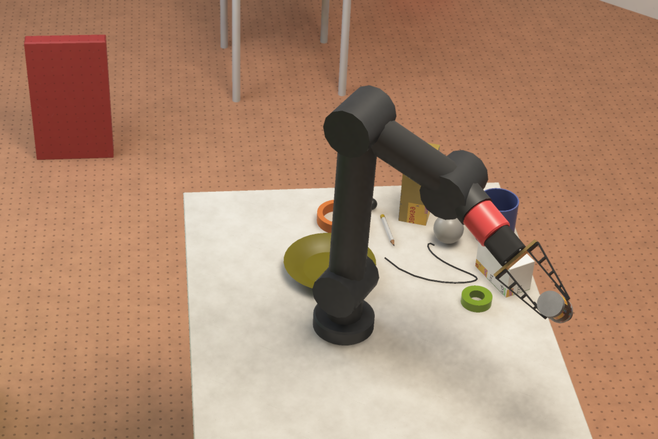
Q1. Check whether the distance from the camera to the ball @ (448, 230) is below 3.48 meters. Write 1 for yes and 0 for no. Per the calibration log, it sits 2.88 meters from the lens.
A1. 1

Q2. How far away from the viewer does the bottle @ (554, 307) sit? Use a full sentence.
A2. The z-distance from the camera to the bottle @ (554, 307) is 2.32 meters.

